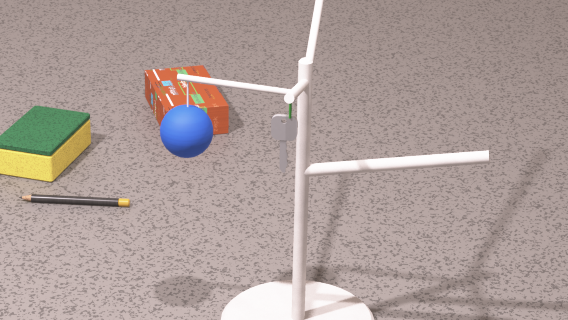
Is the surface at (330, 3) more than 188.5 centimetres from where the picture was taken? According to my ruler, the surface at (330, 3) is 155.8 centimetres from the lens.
nope

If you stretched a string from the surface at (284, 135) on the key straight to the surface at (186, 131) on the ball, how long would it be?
9.1 centimetres

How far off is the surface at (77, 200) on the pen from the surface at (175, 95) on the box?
17.3 centimetres

